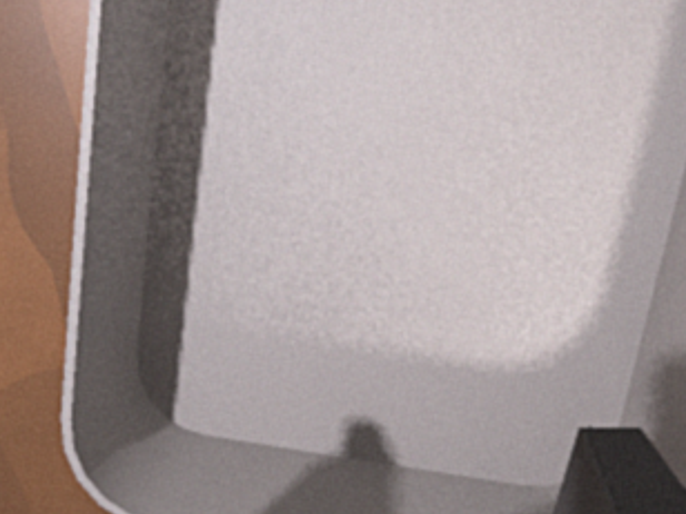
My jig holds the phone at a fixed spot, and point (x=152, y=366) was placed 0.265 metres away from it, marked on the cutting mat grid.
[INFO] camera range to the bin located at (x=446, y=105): 0.238 metres
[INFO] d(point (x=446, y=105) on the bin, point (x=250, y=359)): 0.12 metres
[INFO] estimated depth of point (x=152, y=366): 0.265 metres
